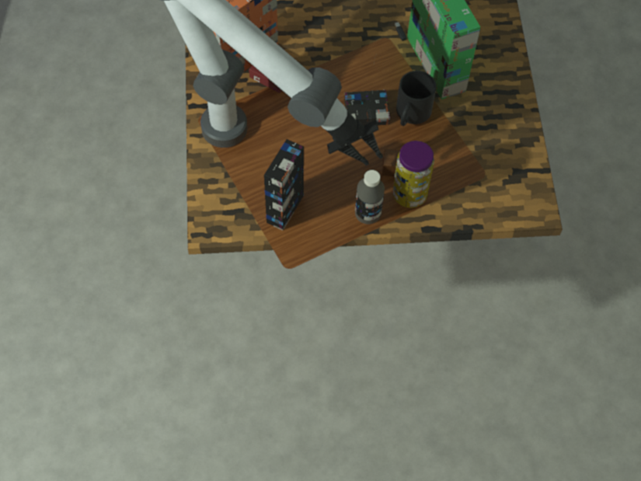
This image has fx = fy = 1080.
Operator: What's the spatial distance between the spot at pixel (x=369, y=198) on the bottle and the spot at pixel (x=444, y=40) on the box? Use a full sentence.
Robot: Going straight from the spot at pixel (x=369, y=198) on the bottle to the spot at pixel (x=444, y=40) on the box covers 0.38 meters.
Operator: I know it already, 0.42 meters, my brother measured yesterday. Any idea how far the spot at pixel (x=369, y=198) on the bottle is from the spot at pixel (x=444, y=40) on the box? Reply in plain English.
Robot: Straight-line distance, the spot at pixel (x=369, y=198) on the bottle to the spot at pixel (x=444, y=40) on the box: 0.42 meters.
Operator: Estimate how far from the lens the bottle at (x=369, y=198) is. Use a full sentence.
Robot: Measured from the camera, the bottle at (x=369, y=198) is 2.33 meters away.
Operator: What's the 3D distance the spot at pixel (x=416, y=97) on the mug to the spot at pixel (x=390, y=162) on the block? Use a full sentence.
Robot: Going straight from the spot at pixel (x=416, y=97) on the mug to the spot at pixel (x=390, y=162) on the block covers 0.23 meters.
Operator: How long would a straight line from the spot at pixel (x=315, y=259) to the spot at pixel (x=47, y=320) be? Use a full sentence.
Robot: A straight line from the spot at pixel (x=315, y=259) to the spot at pixel (x=47, y=320) would be 0.85 meters long.
